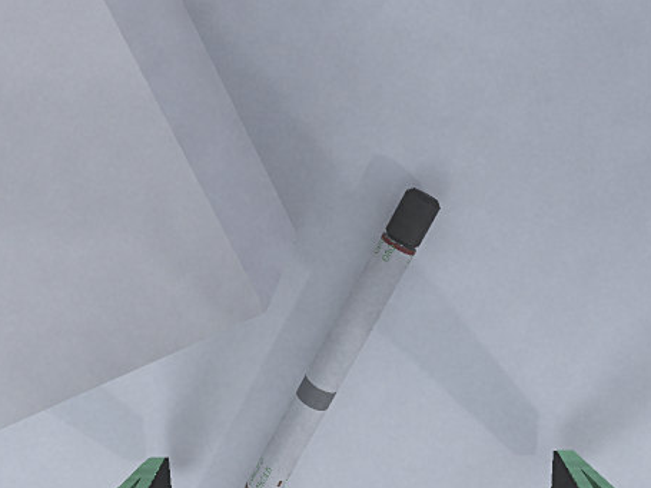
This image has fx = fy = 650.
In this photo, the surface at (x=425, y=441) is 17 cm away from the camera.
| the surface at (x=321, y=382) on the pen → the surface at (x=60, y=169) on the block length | 8.3 cm. |
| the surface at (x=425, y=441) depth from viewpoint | 17 cm. |
